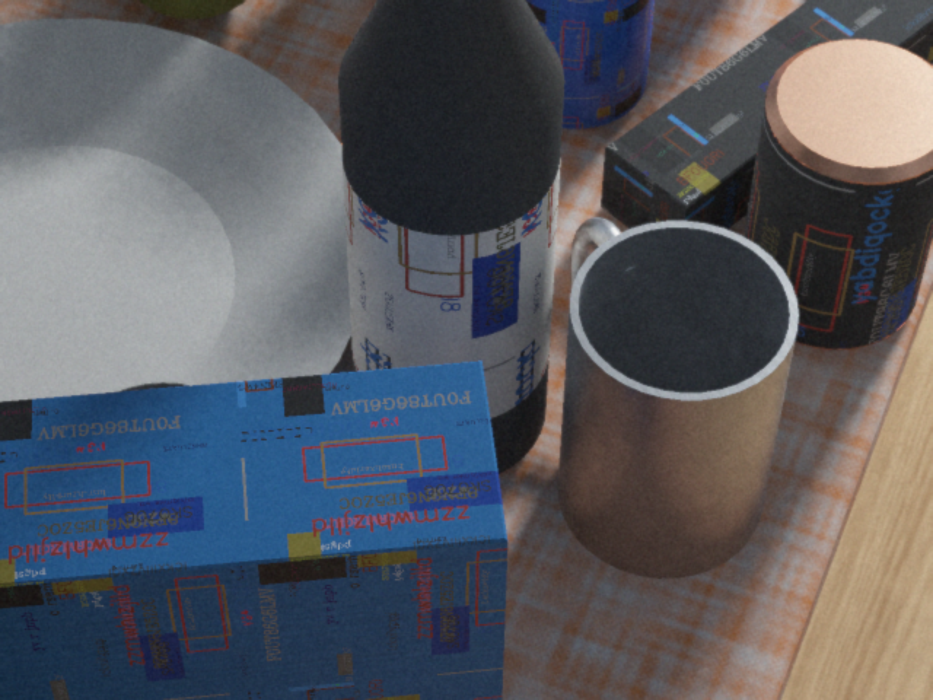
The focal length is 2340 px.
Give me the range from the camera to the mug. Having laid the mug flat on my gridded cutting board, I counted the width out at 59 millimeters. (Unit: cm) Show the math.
True size ≈ 5.9 cm (as stated)
Endpoints: (564, 394), (782, 406)
Size in the image = √((782 - 564)² + (406 - 394)²) = 218 px
Distance = focal length · true size / size in the image = 2340 · 5.9 / 218 = 63.3 cm
